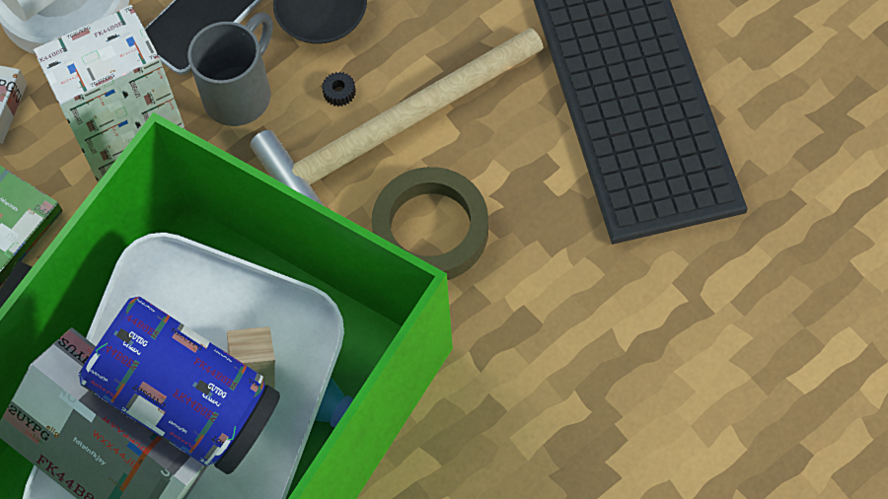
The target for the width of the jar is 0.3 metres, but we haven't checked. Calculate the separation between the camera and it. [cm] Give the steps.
Physical size: about 8.1 cm
Opposite edges: (151, 430), (209, 342)
Apparent size = sqrt((209 - 151)^2 + (430 - 342)^2) = 105 px
Focal length: about 1630 px
Distance = focal length * physical size / apparent size = 1630 * 8.1 / 105 = 125.7 cm
